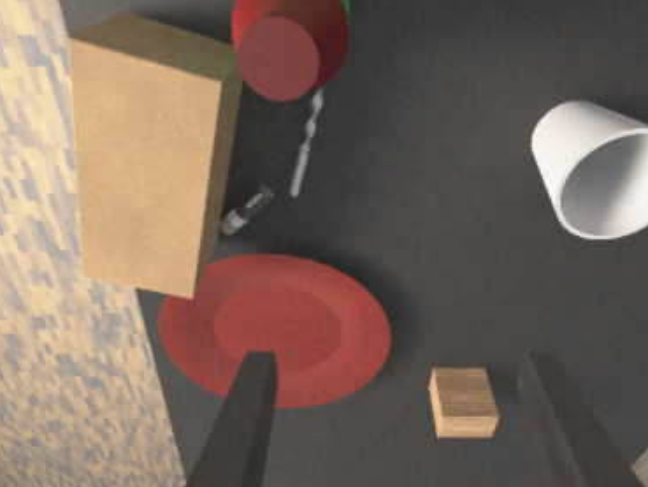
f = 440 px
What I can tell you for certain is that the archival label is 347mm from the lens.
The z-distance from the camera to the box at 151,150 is 257mm.
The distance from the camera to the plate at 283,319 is 435mm.
